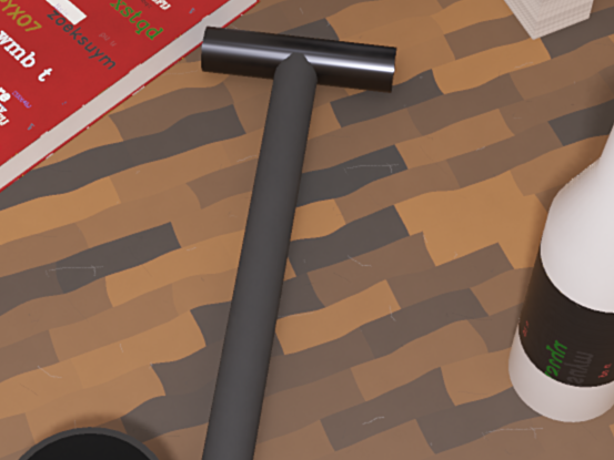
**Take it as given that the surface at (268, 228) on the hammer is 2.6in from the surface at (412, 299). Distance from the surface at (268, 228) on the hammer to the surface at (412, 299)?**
It comes to 2.6in.

